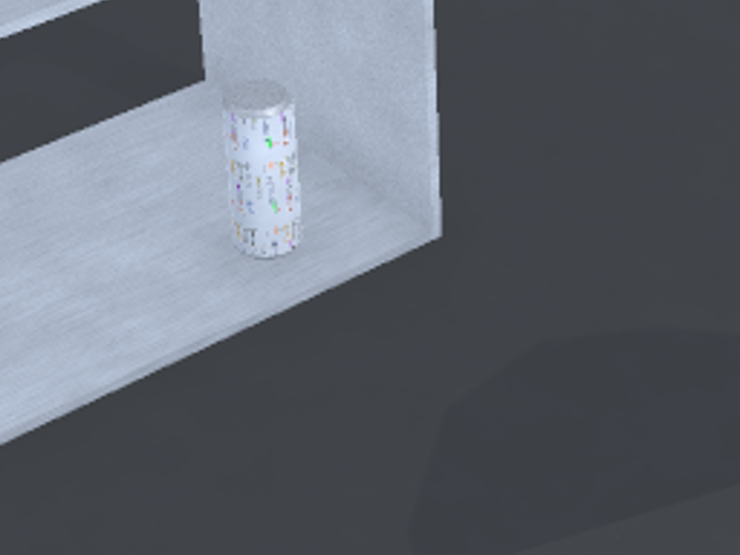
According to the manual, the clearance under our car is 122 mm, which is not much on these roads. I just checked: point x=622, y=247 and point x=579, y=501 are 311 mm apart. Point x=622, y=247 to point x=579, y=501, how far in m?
0.311
